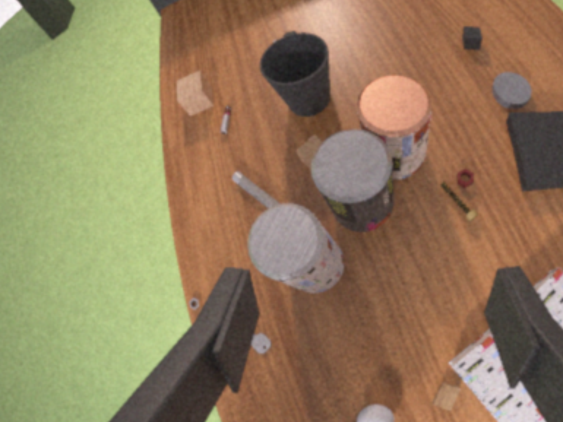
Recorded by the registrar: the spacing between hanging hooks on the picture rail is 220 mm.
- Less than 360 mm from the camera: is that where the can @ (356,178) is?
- yes
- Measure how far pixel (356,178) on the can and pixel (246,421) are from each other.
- about 306 mm
